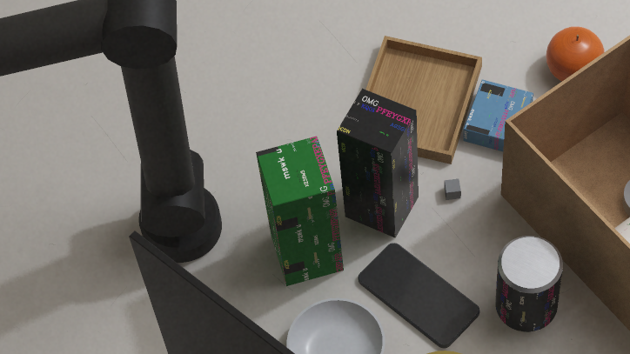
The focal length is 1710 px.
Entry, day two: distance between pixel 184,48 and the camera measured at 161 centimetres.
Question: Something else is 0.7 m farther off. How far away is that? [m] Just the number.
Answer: 2.31

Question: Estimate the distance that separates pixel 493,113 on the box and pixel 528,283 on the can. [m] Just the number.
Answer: 0.21

